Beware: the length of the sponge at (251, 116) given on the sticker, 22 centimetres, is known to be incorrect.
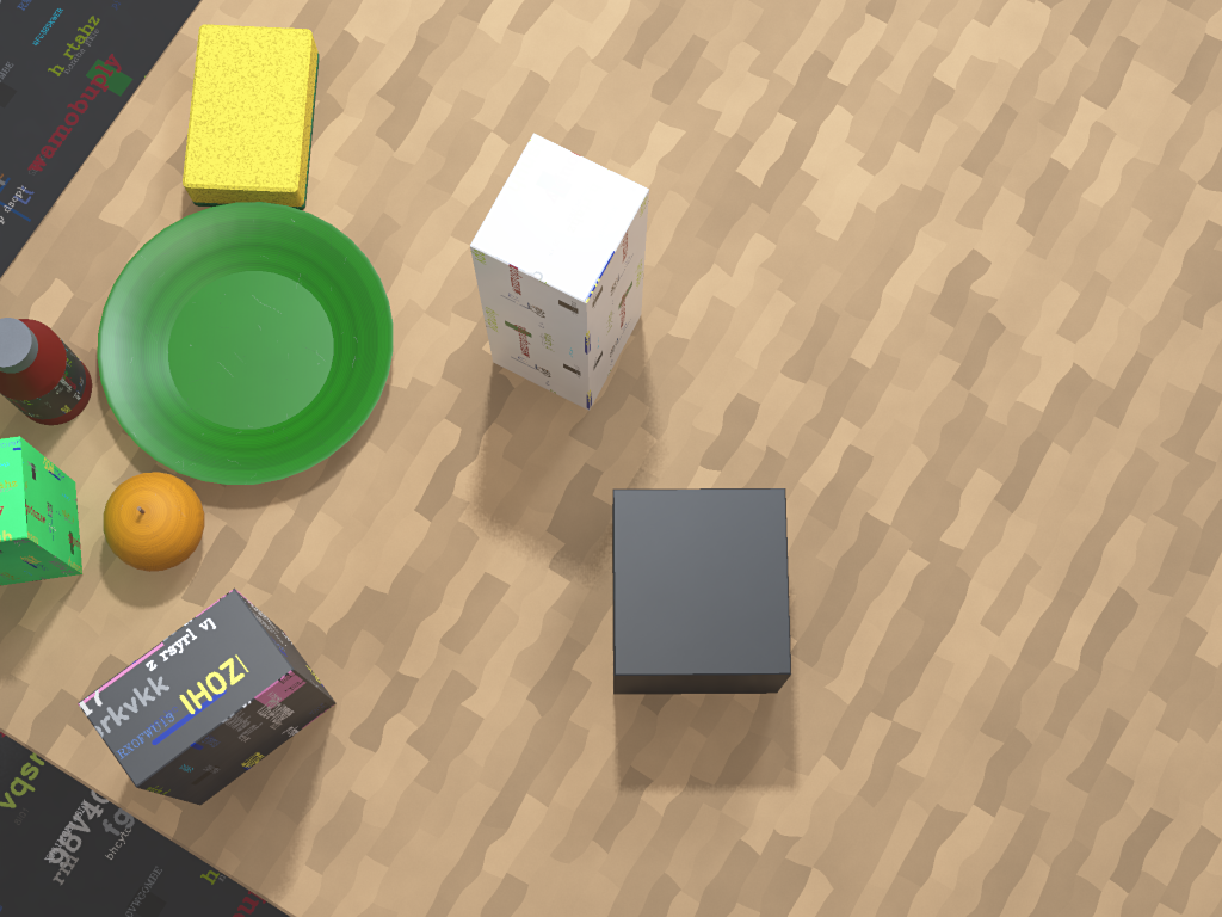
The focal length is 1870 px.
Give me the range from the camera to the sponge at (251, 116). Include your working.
True size ≈ 11.6 cm
Opposite edges: (243, 200), (259, 27)
Apparent size = √((259 − 243)² + (200 − 27)²) = 174 px
Distance from the camera = focal length × true size / apparent size = 1870 × 11.6 / 174 = 124.7 cm
